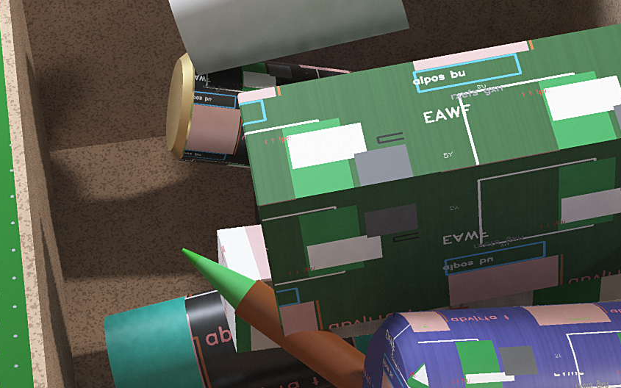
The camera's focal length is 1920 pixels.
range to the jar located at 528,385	73.4 cm
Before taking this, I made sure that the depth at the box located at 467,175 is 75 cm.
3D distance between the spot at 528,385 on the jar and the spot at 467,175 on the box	8.5 cm
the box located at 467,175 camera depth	75 cm
